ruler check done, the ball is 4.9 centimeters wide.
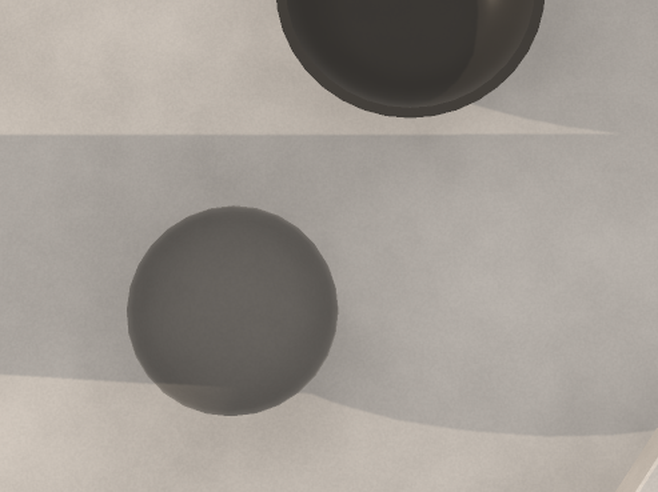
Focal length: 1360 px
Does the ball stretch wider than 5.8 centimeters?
No.
